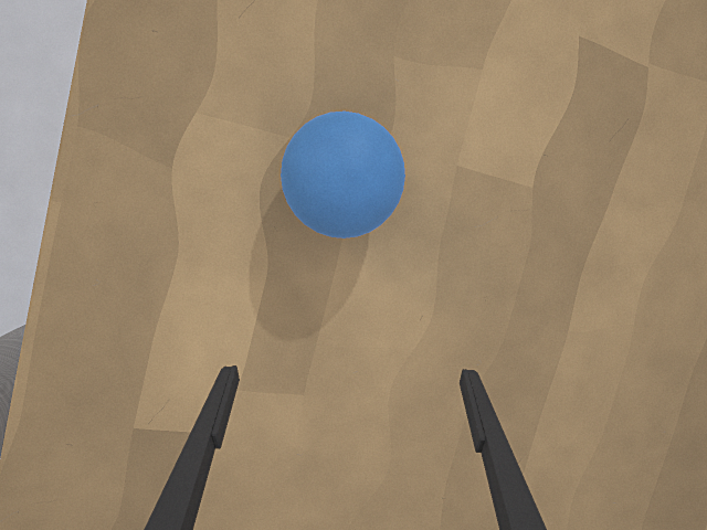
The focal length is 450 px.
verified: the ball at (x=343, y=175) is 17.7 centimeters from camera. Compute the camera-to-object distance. 17.7 centimeters.
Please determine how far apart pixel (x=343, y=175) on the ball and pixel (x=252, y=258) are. 8 centimeters
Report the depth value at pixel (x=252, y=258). Depth: 23.2 centimeters.
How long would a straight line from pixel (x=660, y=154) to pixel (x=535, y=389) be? Straight line: 15.6 centimeters.
